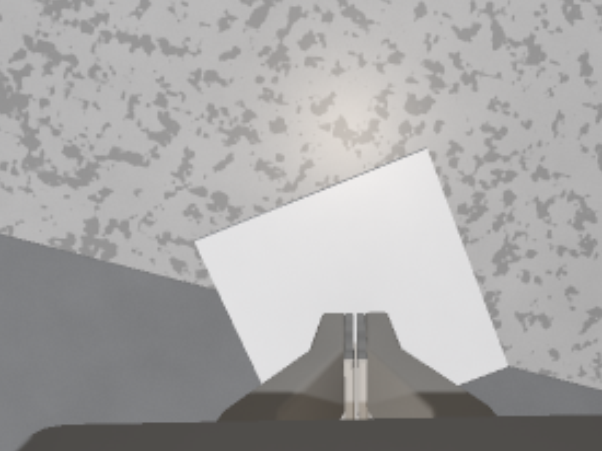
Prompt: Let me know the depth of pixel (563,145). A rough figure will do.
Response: 17cm

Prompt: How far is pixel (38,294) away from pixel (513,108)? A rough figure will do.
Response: 17cm

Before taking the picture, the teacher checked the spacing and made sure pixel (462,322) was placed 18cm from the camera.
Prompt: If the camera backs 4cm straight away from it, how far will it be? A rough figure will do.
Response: 22cm

